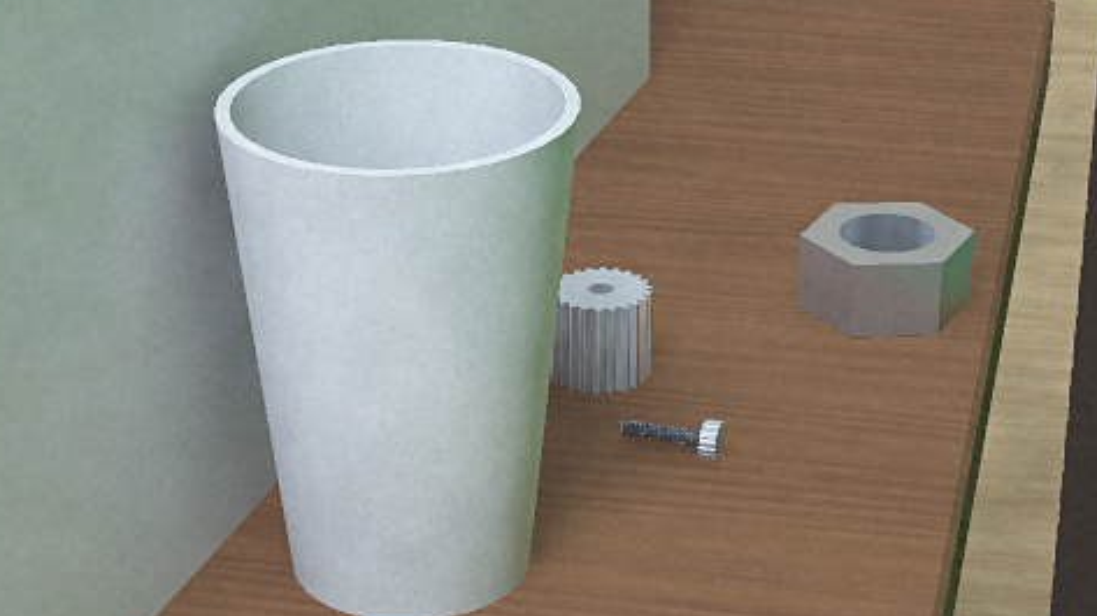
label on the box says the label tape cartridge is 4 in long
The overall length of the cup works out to 5 in.
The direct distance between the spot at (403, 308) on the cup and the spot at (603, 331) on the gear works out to 5 in.
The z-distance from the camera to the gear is 29 in.
